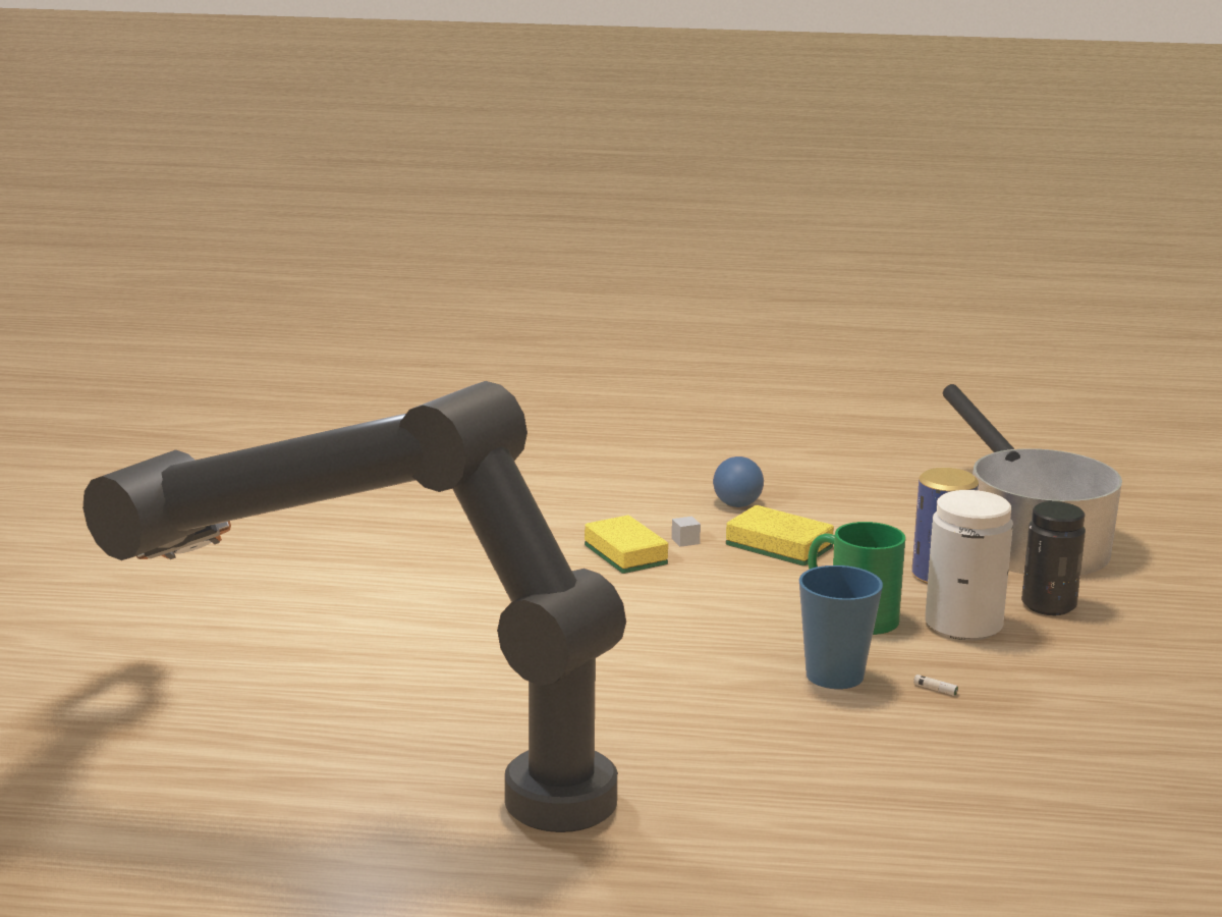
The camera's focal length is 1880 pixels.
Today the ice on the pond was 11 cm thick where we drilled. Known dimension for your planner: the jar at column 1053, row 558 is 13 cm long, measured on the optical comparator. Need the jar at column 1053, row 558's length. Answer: 13 cm.
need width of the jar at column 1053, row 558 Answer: 6 cm wide.
